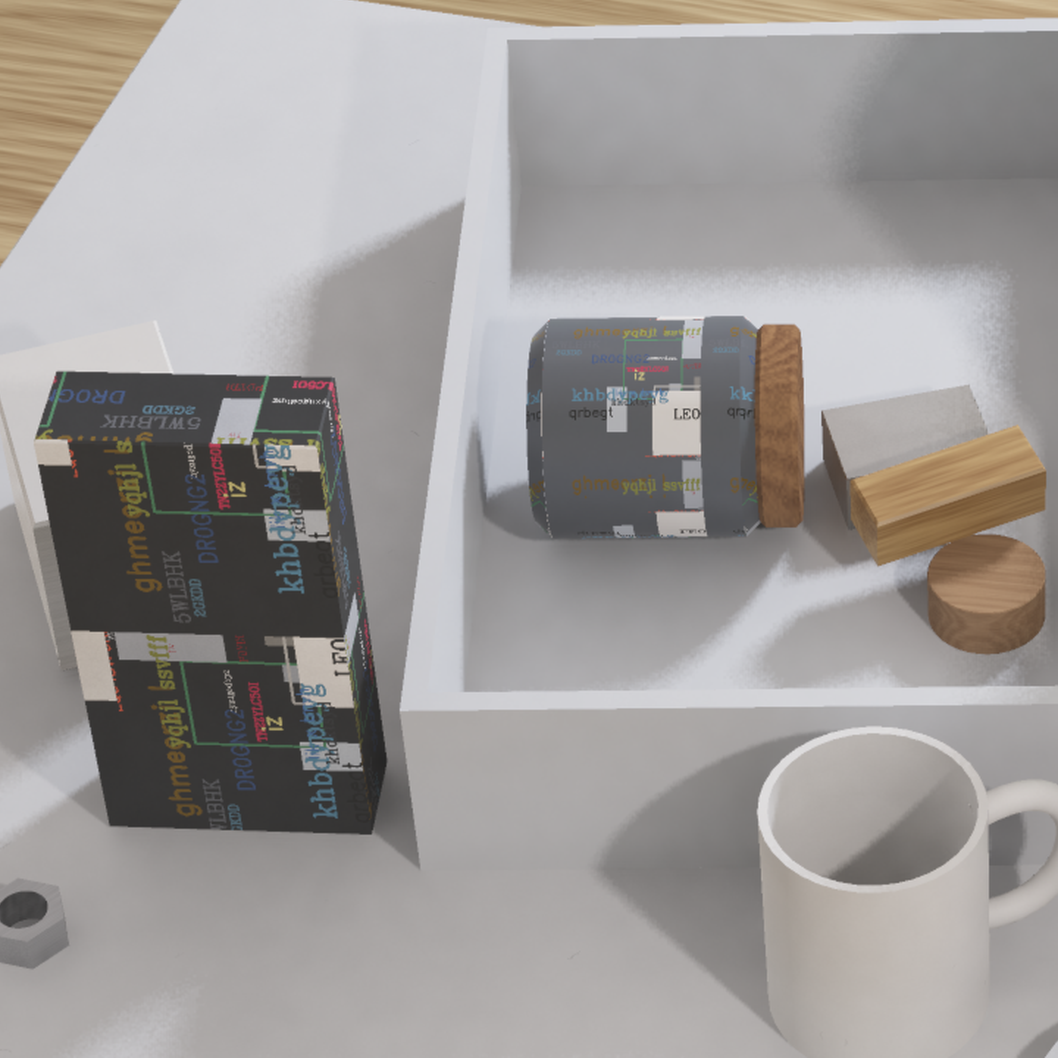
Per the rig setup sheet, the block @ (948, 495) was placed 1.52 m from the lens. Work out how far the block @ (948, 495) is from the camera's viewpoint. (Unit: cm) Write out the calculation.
Depth ≈ 152.0 cm, as given
No estimate is needed, so the answer is 152.0 cm.
